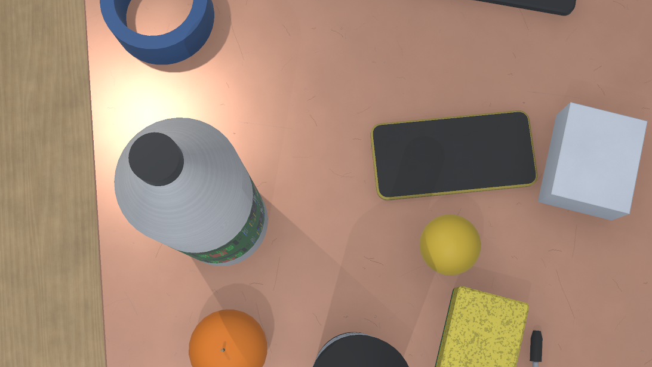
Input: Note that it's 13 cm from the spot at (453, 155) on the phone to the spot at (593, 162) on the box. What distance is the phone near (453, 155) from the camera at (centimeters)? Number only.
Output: 78.9
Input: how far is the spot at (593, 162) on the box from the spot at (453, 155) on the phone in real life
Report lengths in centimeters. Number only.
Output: 13
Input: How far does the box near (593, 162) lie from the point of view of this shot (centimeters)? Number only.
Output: 74.4
